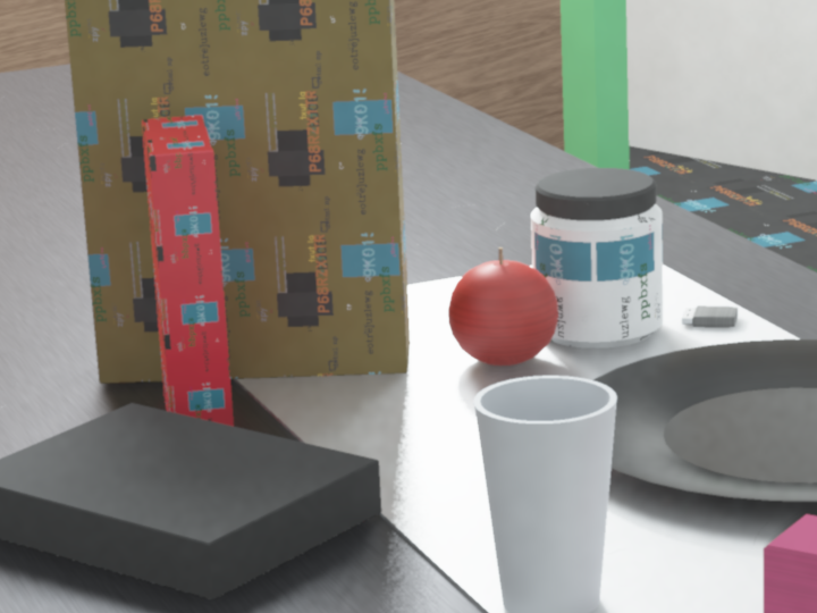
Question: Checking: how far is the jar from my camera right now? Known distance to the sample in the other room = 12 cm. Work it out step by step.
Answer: True size ≈ 7.9 cm
Endpoints: (533, 259), (662, 257)
Apparent size = √((662 − 533)² + (259 − 257)²) = 129 px
Focal length ≈ 2610 px
Depth = focal length × true size / apparent size = 2610 × 7.9 / 129 = 159.8 cm
